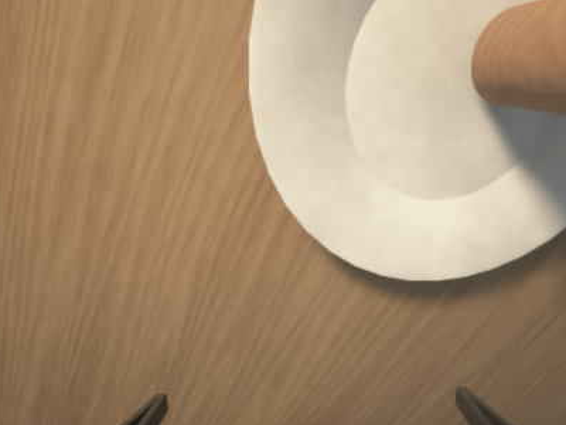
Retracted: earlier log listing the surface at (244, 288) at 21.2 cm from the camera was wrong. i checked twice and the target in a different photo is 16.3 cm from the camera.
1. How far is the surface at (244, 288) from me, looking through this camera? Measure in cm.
Close to 16.9 centimetres.
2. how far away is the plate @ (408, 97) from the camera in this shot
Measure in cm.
Looks like 13.5 centimetres.
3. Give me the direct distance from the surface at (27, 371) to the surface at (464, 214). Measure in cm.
About 23.3 centimetres apart.
